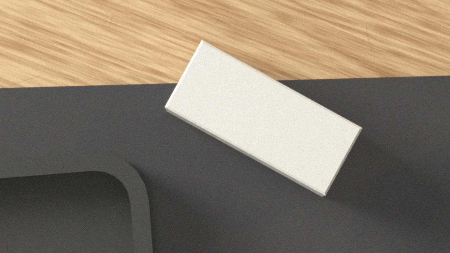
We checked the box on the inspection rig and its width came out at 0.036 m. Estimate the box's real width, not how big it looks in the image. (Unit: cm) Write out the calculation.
True size ≈ 3.6 cm (given)
No estimate is needed, so the answer is 3.6 cm.
